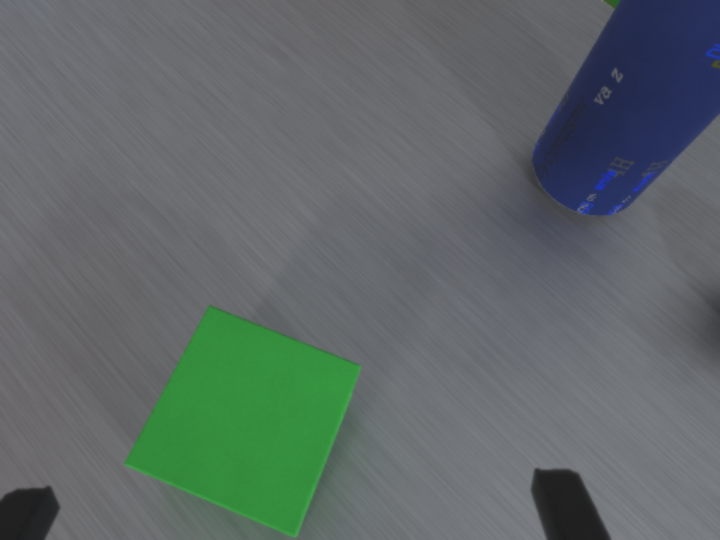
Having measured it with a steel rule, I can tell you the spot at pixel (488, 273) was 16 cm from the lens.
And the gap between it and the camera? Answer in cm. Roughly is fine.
No need to estimate: it's 16 cm.
